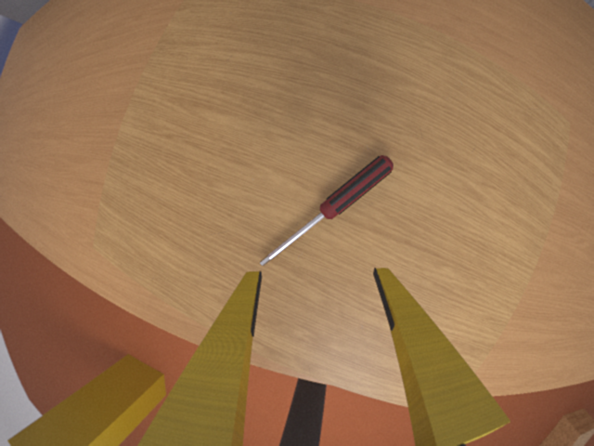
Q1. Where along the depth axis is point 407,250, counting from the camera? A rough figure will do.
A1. 0.21m

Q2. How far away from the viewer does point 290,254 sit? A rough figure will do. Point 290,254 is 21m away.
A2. That 21m doesn't fit this picture. I'd estimate 0.22m.

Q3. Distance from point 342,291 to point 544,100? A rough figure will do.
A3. 0.31m

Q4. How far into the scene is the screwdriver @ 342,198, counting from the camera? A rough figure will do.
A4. 0.2m

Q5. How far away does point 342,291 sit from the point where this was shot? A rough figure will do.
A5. 0.22m

